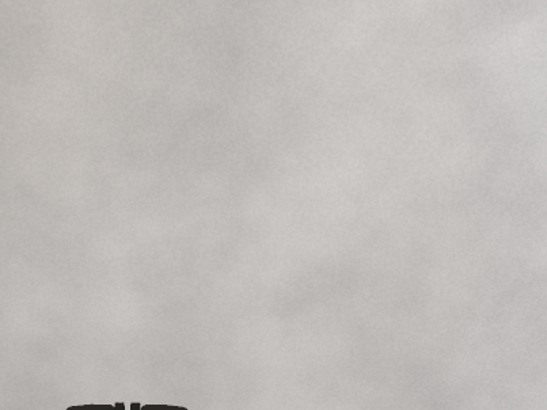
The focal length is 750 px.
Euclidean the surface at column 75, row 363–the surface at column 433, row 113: 133 mm
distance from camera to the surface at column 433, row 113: 207 mm
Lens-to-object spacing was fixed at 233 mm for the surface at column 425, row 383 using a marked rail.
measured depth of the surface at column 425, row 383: 233 mm
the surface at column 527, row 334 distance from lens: 227 mm
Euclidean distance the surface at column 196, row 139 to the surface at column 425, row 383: 105 mm
